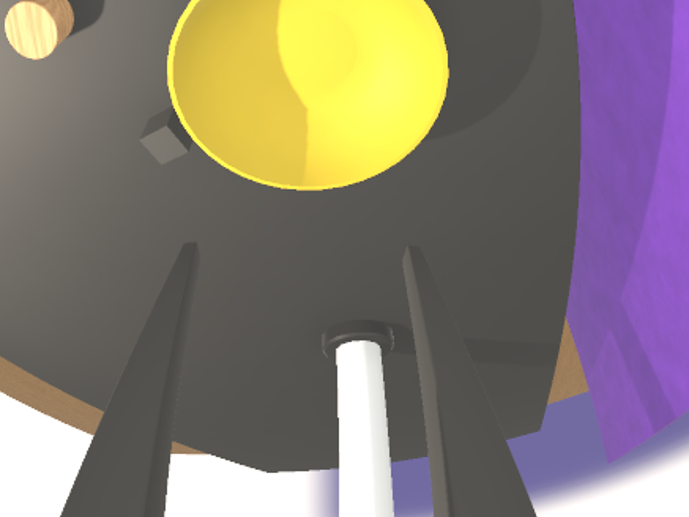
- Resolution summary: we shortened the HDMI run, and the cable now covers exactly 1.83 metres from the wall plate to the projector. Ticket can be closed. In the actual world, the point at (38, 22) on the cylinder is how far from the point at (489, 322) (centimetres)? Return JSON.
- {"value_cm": 57}
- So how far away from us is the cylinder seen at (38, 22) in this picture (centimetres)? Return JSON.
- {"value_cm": 18}
